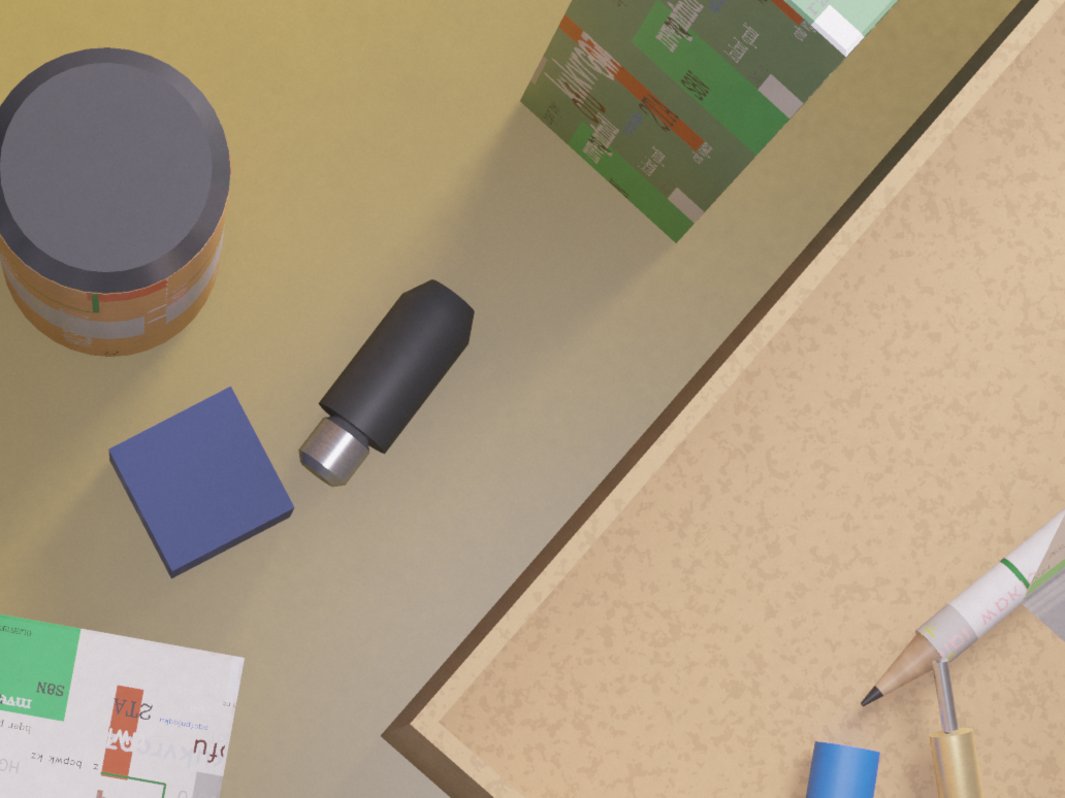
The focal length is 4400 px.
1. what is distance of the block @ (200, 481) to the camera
40.5 inches
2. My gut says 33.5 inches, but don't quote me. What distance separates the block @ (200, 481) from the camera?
40.5 inches
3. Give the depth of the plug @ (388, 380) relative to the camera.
41.2 inches
